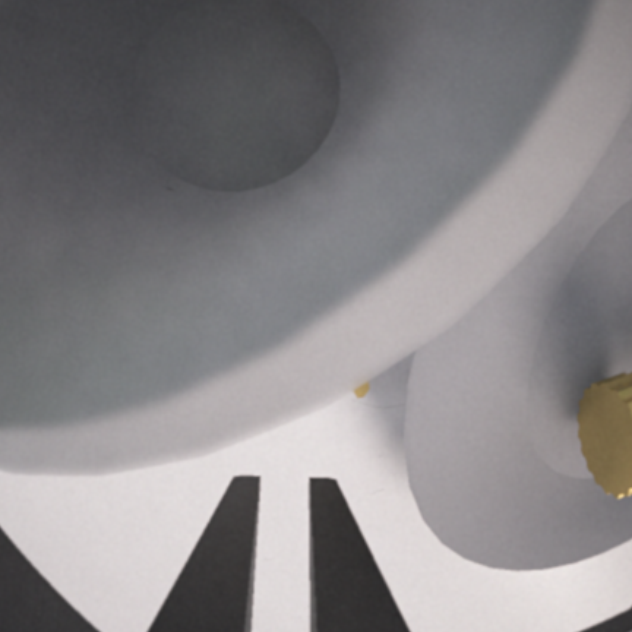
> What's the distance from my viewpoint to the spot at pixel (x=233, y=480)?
10.6 centimeters.
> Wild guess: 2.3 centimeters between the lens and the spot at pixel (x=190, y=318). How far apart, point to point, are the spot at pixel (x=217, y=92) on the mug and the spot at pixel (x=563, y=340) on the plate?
14.5 centimeters.
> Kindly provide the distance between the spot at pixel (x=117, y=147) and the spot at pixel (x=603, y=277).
16.3 centimeters.
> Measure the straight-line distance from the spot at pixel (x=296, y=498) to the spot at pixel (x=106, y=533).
10.8 centimeters.
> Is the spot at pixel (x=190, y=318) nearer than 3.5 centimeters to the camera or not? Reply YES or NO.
YES.
